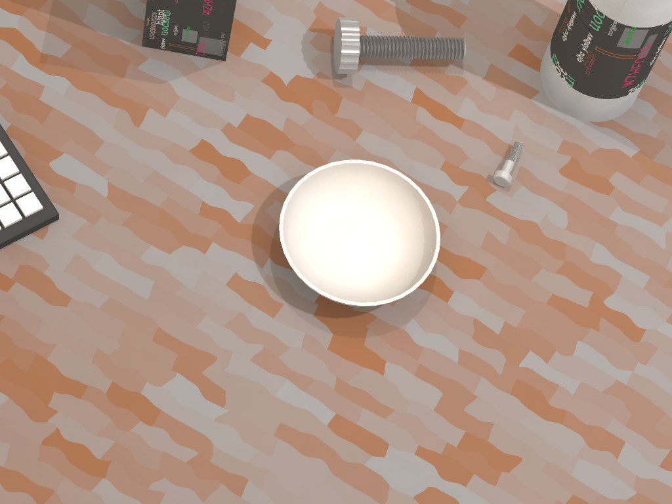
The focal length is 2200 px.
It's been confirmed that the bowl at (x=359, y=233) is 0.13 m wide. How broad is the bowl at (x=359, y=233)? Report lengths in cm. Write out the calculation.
Actual size = 13.0 cm (given)
No estimate is needed, so the answer is 13.0 cm.
